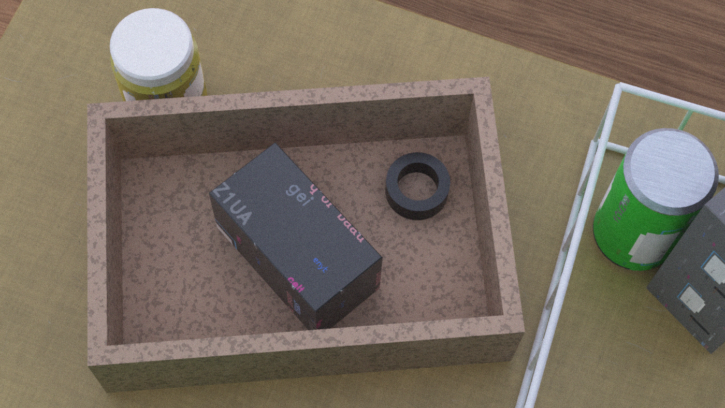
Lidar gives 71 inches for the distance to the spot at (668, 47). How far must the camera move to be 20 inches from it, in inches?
51 inches
